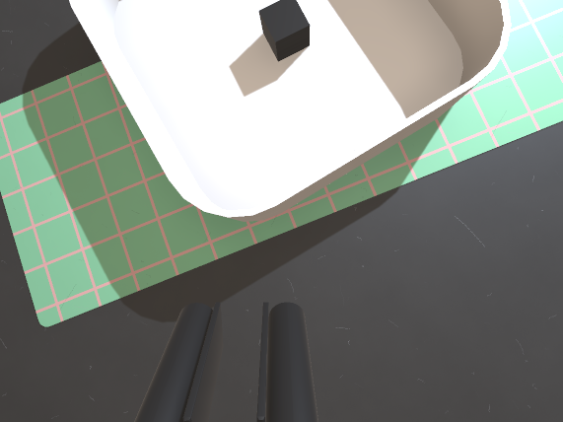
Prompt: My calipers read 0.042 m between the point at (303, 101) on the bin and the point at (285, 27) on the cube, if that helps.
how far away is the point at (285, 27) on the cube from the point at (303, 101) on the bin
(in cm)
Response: 4.2 cm.

